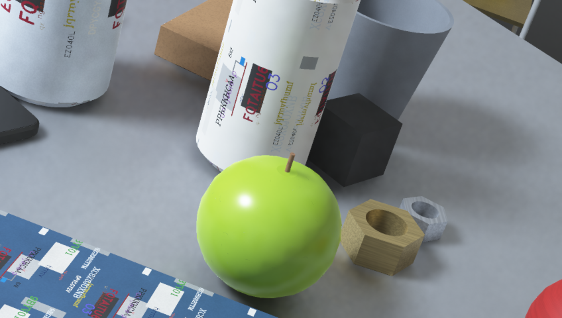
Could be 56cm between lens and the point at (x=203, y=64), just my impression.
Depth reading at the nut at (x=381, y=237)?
I'd say 60cm.
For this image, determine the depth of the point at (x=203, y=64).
About 74.2cm.
